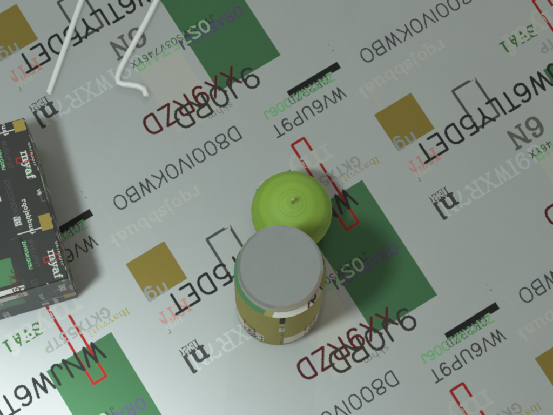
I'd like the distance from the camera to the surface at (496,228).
1.38m.

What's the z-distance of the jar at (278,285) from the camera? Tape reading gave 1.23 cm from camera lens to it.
Roughly 1.23m. The 1.23 cm figure must have the wrong number or unit.

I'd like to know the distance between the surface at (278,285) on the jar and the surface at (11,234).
0.21m.

